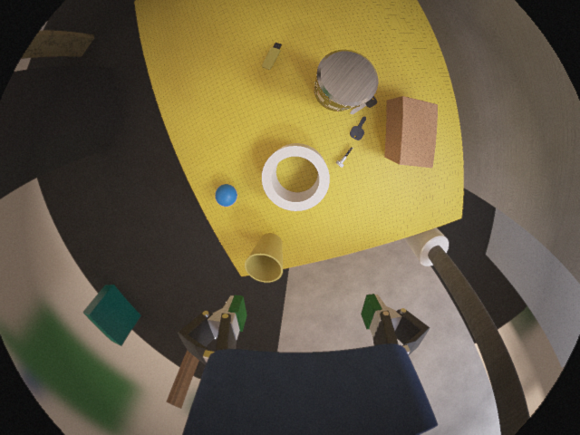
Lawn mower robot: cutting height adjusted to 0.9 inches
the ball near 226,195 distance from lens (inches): 13
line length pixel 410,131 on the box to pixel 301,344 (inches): 25
